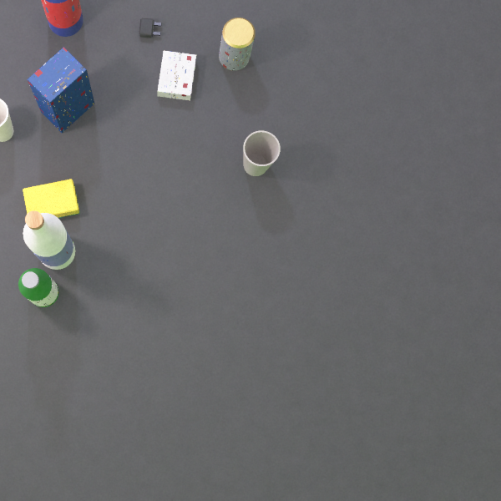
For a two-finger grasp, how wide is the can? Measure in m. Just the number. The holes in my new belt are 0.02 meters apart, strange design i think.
0.06

